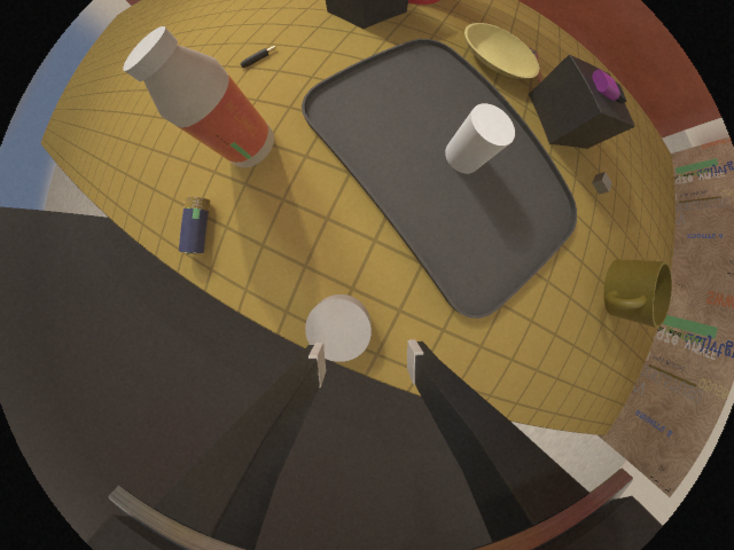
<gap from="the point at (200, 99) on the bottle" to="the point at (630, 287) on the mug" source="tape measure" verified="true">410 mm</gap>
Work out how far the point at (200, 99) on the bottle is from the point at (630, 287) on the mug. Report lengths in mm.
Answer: 410 mm
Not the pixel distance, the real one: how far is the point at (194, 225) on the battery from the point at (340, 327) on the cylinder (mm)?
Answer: Roughly 157 mm
